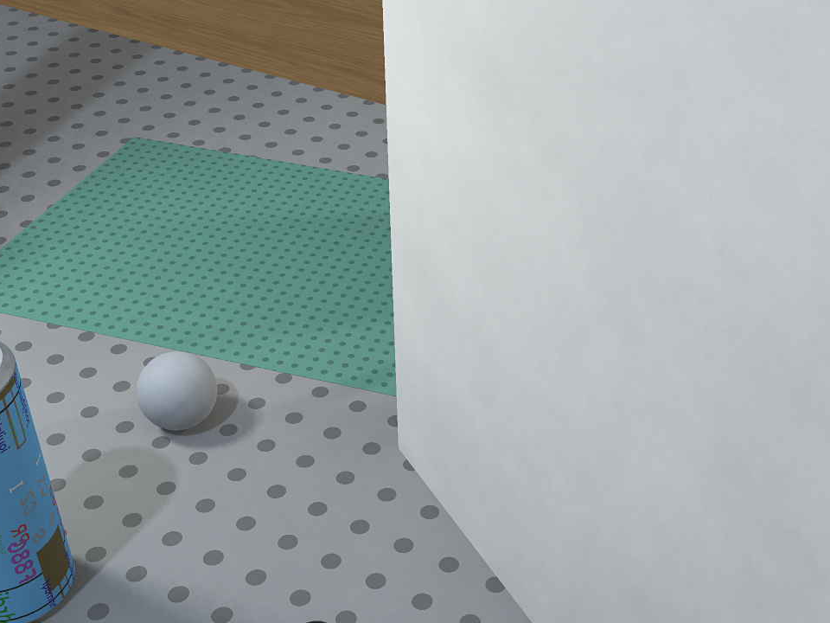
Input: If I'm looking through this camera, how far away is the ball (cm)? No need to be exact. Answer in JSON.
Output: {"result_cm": 60}
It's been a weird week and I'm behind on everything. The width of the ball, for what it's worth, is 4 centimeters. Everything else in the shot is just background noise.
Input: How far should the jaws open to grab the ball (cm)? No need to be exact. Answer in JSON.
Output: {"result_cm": 4}
